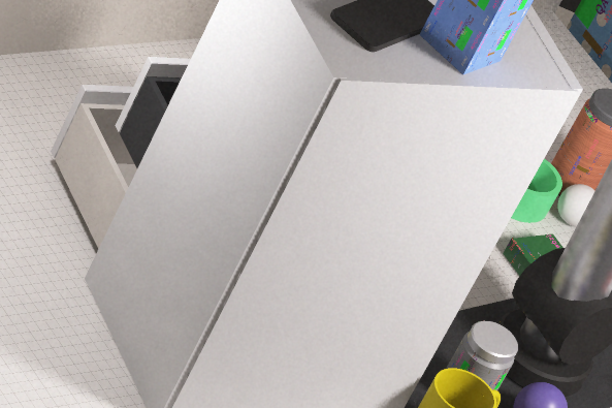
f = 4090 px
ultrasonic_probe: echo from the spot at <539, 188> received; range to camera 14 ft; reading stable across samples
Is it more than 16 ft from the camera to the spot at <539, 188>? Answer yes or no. no
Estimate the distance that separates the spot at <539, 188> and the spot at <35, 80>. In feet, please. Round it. 2
